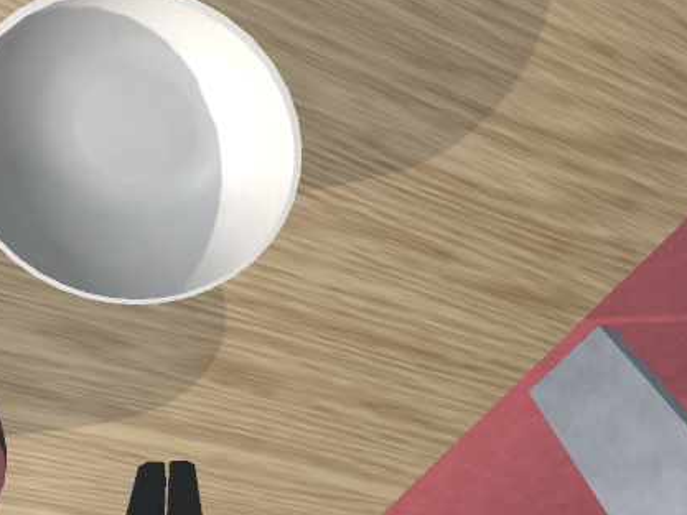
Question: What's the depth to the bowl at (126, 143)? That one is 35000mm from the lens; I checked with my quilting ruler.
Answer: That 35000mm doesn't fit this picture. I'd estimate 255mm.

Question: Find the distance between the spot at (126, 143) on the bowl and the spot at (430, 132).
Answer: 146mm.

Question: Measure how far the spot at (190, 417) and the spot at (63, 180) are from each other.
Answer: 193mm.

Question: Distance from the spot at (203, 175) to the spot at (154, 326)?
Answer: 106mm.

